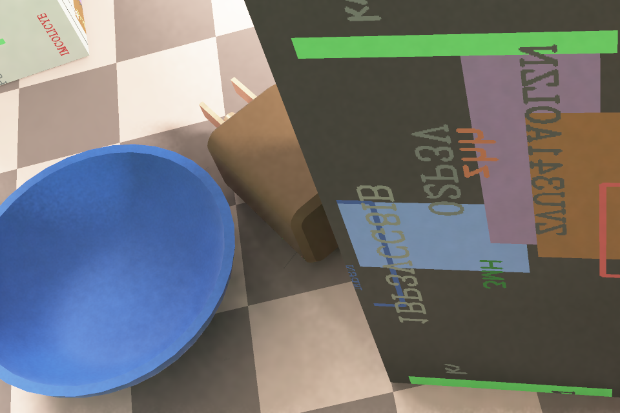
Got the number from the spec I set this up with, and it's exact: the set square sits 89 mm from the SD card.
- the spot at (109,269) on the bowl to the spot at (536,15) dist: 196 mm
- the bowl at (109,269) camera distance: 330 mm
